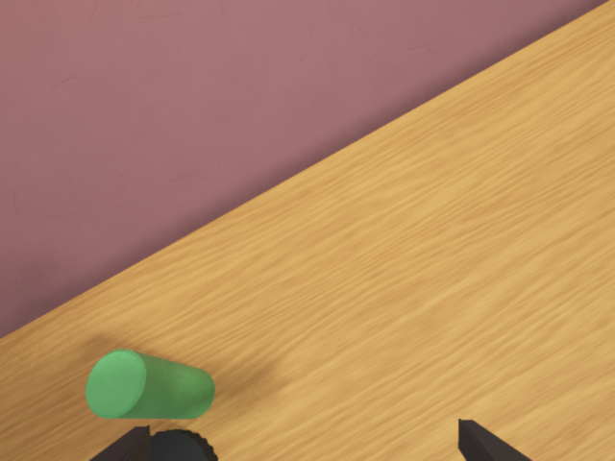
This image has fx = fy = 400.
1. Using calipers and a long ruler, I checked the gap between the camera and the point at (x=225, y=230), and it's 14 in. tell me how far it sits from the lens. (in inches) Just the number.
14
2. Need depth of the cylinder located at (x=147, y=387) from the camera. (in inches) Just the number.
8.4
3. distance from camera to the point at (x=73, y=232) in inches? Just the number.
25.7
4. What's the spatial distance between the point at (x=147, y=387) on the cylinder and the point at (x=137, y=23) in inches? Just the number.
16.2
